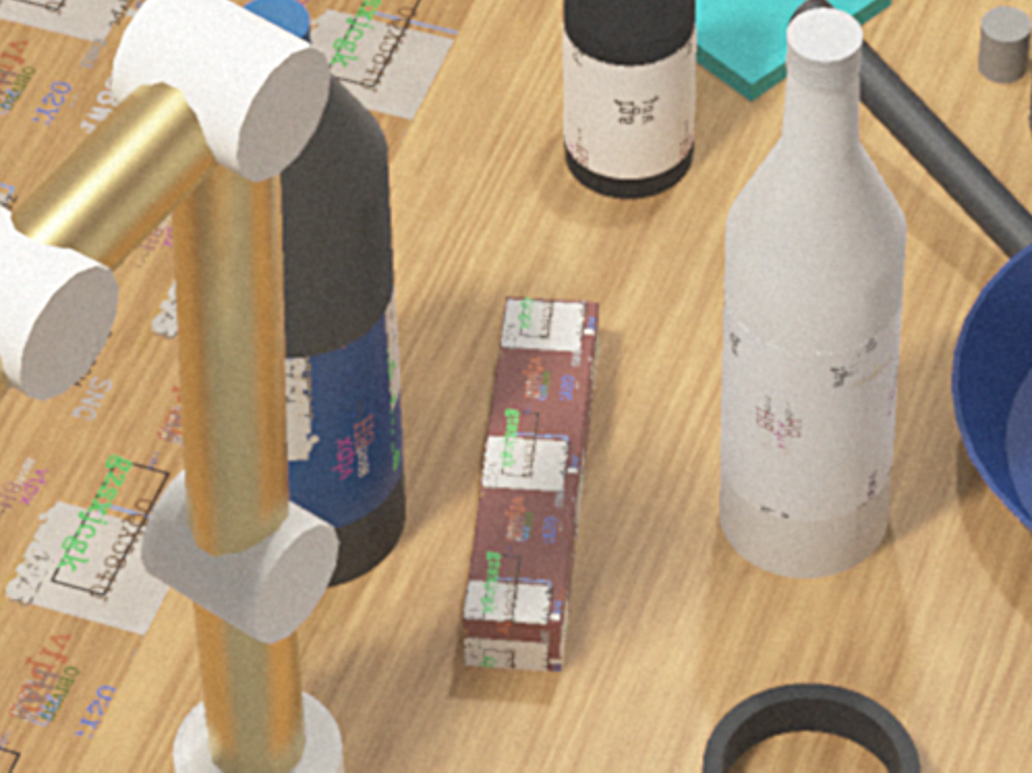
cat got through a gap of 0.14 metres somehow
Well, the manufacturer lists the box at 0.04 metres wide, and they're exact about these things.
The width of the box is 0.04 metres.
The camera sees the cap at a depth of 2.06 metres.
